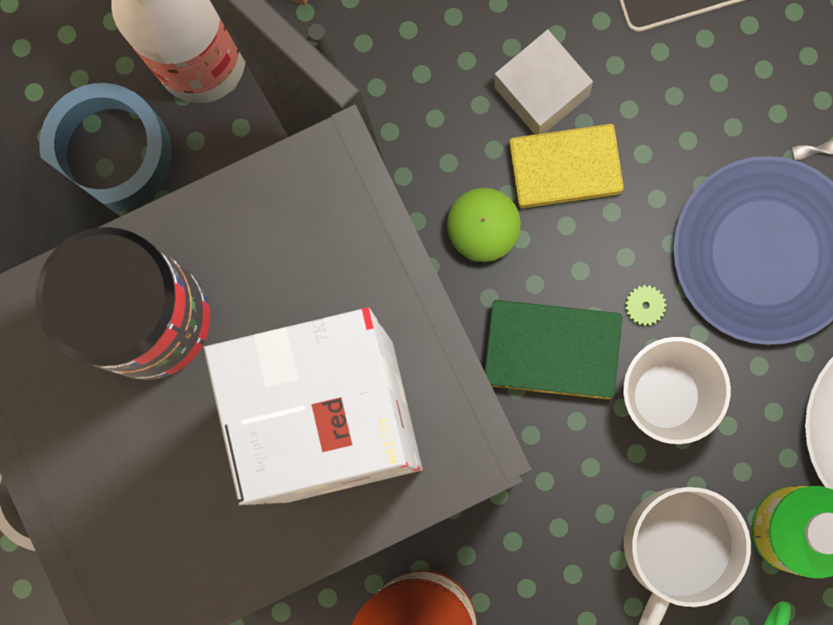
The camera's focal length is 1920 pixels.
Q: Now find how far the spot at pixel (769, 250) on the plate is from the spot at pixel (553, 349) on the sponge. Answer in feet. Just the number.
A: 0.7
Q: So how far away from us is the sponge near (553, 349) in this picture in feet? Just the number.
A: 5.1
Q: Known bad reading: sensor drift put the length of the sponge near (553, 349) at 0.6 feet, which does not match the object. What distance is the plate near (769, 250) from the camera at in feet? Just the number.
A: 5.2
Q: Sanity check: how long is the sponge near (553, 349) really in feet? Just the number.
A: 0.3
